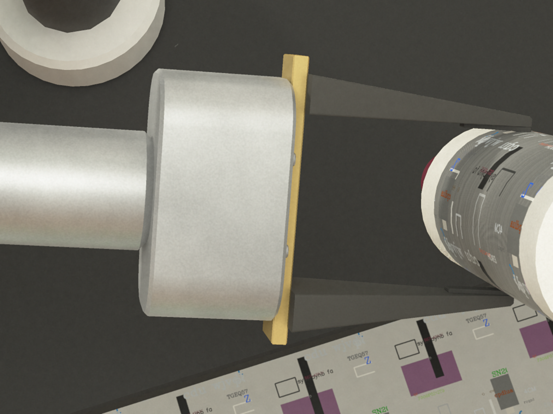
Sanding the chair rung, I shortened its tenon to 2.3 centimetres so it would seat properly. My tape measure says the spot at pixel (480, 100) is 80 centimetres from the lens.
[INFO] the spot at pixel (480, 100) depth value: 80 centimetres
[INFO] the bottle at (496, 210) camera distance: 46.5 centimetres
